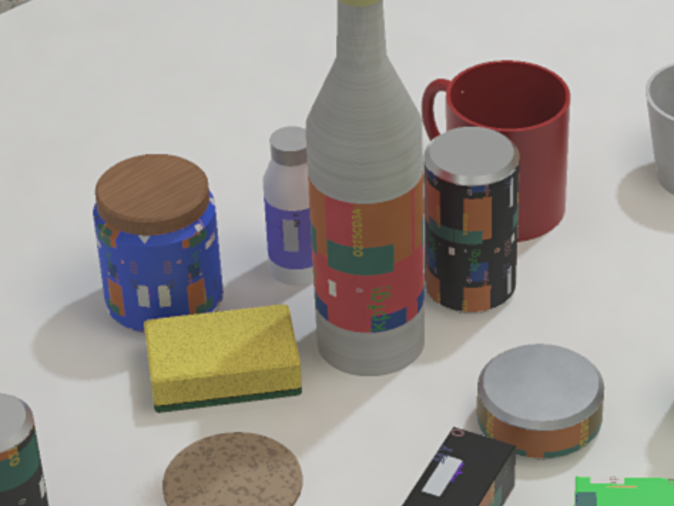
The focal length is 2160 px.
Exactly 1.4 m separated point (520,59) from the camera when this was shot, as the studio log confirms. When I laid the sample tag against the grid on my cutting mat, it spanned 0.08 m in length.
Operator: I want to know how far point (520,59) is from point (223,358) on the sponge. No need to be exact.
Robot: 0.4 m
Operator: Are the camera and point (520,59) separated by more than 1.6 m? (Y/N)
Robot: N
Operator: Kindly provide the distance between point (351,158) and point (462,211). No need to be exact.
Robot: 0.1 m
